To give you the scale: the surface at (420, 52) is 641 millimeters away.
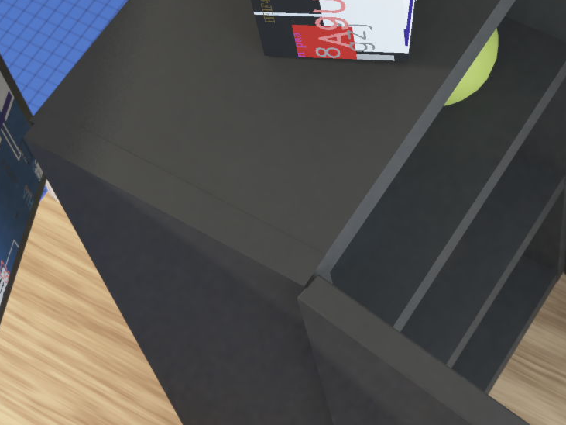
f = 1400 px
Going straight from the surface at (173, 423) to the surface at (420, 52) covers 500 millimeters.
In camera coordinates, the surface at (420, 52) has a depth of 641 millimeters.
